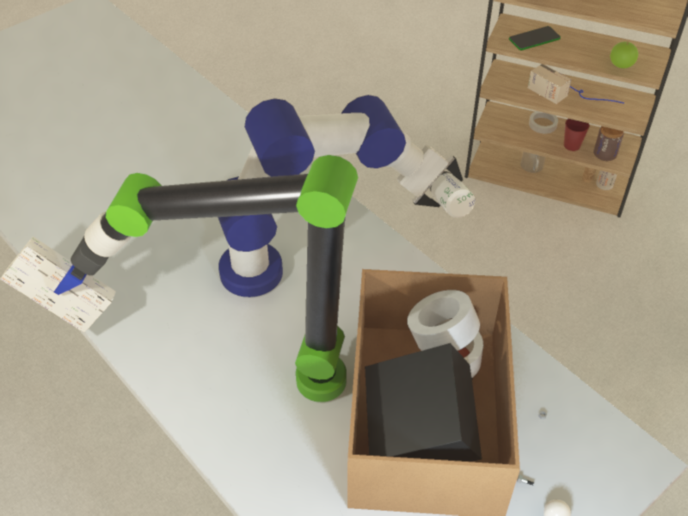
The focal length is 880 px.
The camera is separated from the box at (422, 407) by 1.4 meters.
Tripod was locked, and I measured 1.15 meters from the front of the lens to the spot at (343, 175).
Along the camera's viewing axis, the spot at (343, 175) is 1.15 meters out.
